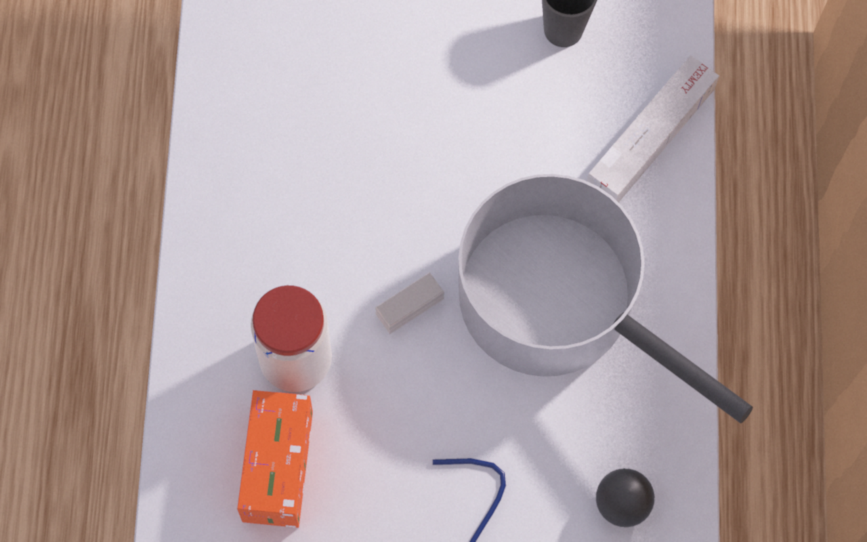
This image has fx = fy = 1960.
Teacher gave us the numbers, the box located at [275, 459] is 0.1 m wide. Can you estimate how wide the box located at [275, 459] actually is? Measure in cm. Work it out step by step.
Real size: about 10.0 cm, as given
There's nothing to calculate: the width is 10.0 cm.
